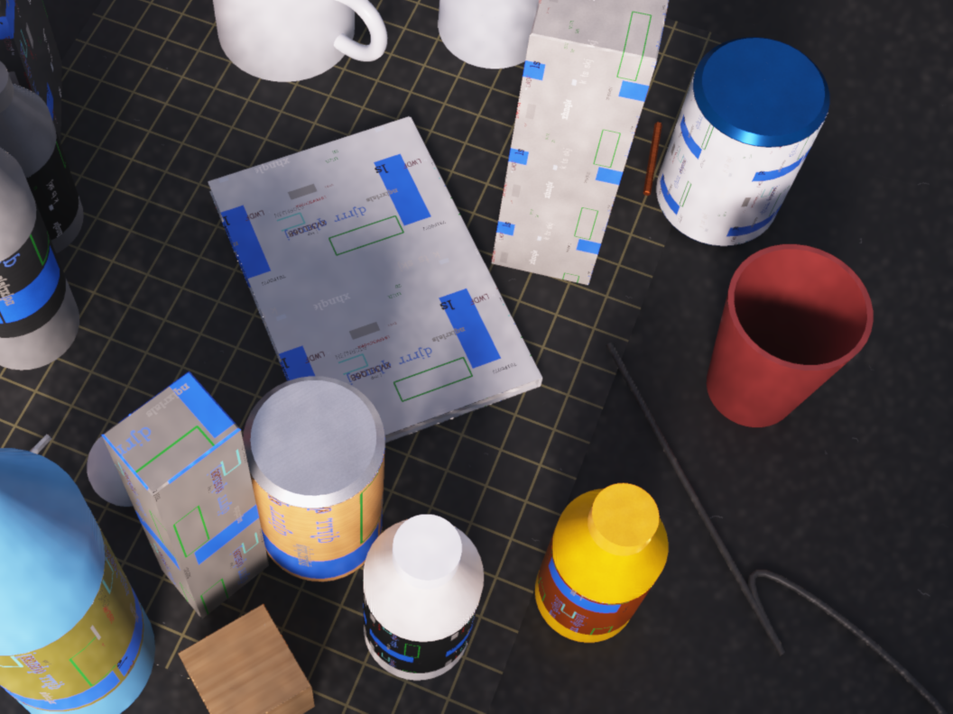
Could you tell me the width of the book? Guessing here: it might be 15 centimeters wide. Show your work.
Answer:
Depth: about 77.7 cm
Edge pixels: (265, 328), (474, 242)
Size in the image = sqrt((474 - 265)^2 + (328 - 242)^2) = 226 px
Focal length: about 1340 px
Physical size = depth * size in the image / focal length = 77.7 * 226 / 1340 = 13.1 cm
